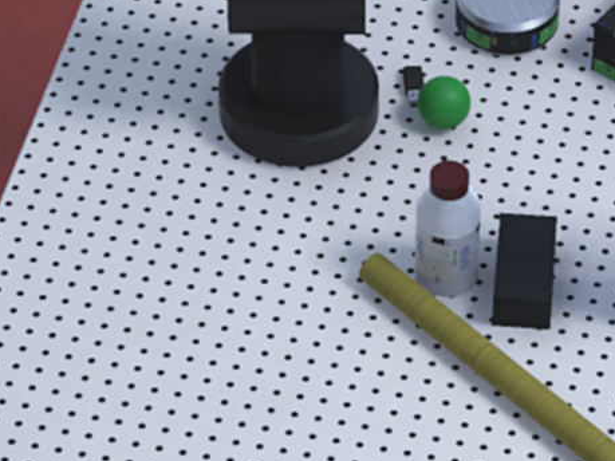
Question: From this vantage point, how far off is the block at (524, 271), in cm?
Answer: 273 centimeters

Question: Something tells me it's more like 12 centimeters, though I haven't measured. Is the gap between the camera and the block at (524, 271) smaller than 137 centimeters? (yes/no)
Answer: No

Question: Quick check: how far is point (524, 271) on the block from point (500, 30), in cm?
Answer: 27 centimeters

